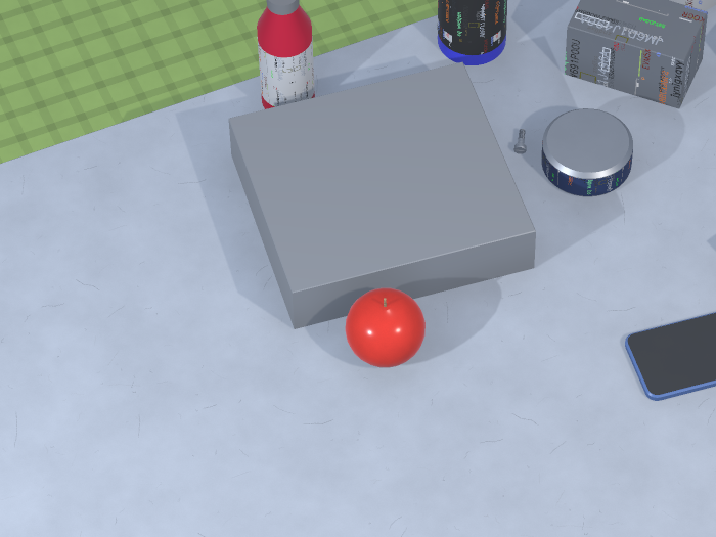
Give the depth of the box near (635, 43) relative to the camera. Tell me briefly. I'd estimate 281 centimeters.
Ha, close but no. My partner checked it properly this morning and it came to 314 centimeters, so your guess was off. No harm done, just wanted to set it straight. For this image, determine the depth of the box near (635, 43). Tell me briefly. The depth is 314 centimeters.
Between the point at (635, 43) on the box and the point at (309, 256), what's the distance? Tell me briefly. 43 centimeters
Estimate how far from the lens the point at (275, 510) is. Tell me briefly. That's 289 centimeters.
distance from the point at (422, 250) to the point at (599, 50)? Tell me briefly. It comes to 33 centimeters.
